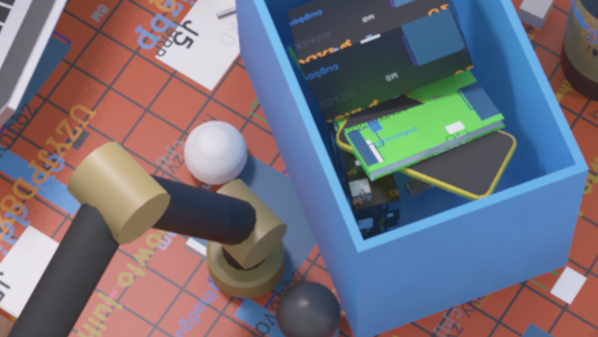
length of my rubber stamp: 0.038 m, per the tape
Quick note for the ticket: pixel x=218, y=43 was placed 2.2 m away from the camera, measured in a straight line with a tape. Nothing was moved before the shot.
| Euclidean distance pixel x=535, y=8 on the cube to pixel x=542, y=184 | 0.3 m |
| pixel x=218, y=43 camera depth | 2.2 m |
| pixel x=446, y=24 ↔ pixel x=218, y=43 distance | 0.3 m |
